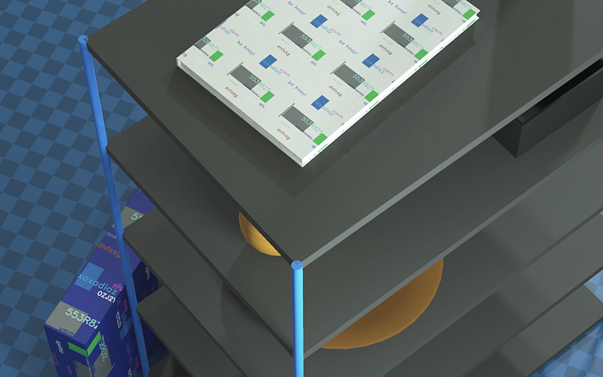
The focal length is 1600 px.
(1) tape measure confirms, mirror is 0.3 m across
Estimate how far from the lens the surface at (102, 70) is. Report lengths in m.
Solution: 2.13
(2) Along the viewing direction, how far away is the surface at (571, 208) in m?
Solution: 1.63
